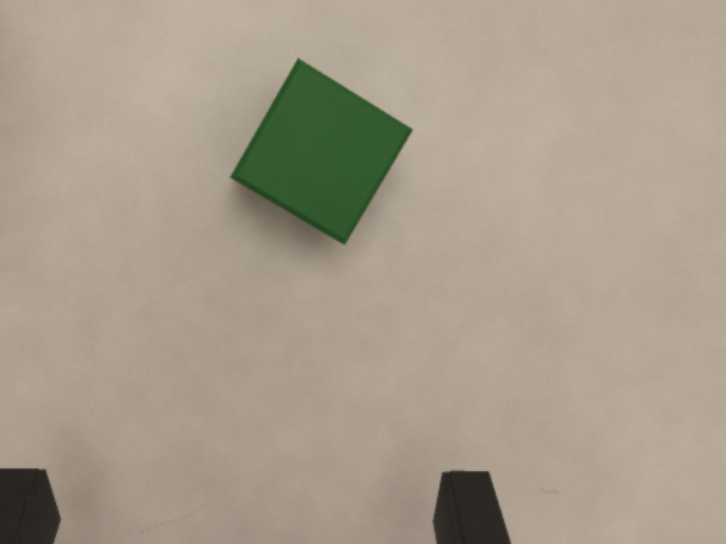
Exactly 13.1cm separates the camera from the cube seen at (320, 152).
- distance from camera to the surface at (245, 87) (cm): 15.1
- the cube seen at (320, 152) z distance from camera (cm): 13.1
